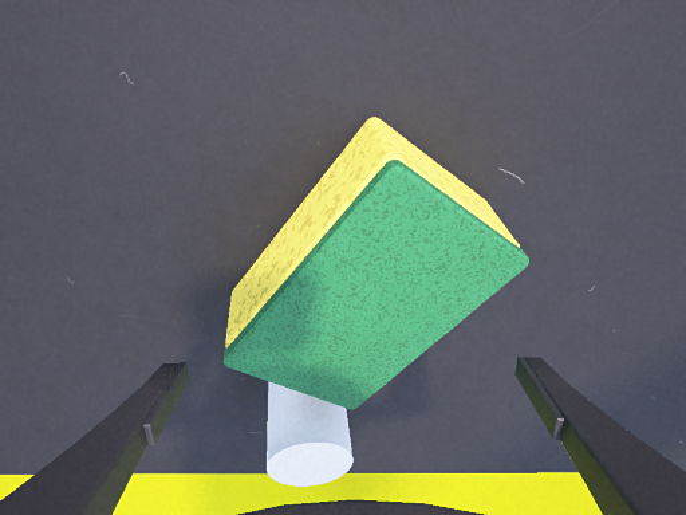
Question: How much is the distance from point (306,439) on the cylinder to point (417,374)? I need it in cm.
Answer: It's about 7.5 cm.

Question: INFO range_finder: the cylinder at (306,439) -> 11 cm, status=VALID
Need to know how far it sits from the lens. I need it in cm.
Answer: It's 11 cm away.

